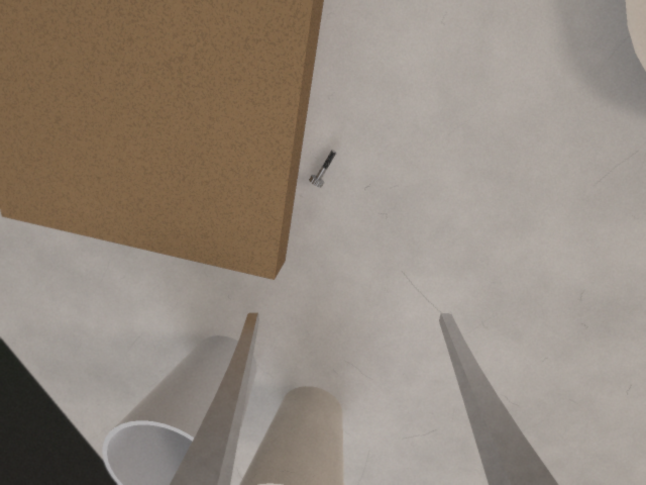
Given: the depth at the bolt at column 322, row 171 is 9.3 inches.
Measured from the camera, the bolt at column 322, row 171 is 9.3 inches away.
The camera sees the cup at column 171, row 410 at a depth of 8.7 inches.
